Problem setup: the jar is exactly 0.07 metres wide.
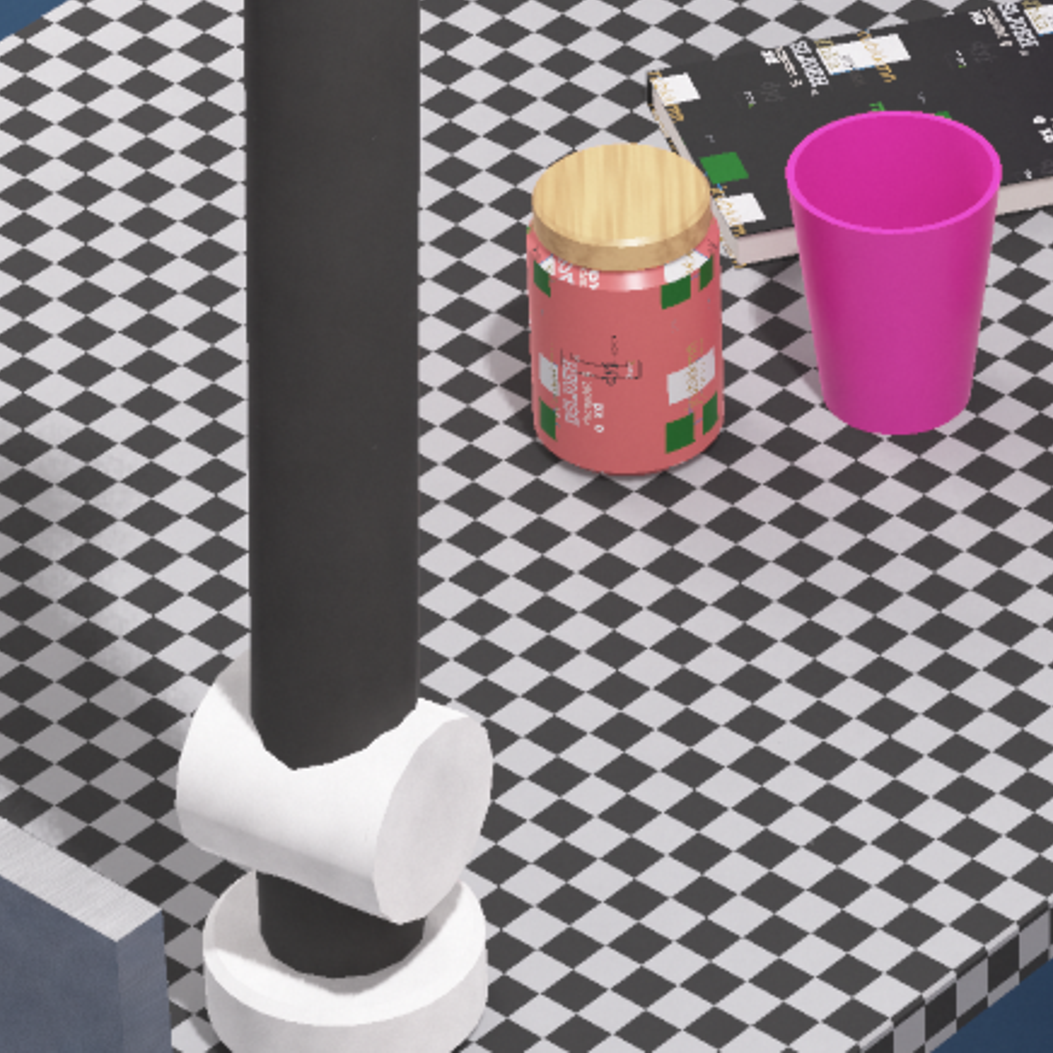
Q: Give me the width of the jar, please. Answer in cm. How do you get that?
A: True size ~ 7.0 cm (given)
So the width is 7.0 cm.
